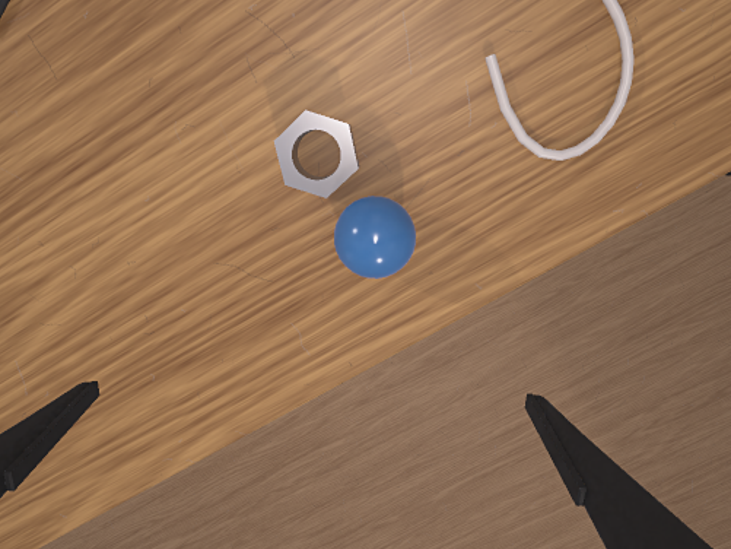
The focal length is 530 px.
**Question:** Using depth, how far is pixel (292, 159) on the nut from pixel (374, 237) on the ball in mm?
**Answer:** 59

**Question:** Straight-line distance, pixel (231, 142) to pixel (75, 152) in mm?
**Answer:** 86

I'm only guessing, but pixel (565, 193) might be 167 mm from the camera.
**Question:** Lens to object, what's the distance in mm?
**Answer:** 287

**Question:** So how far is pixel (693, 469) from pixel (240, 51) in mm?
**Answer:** 1348

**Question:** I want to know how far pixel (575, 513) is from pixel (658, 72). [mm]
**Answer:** 1215

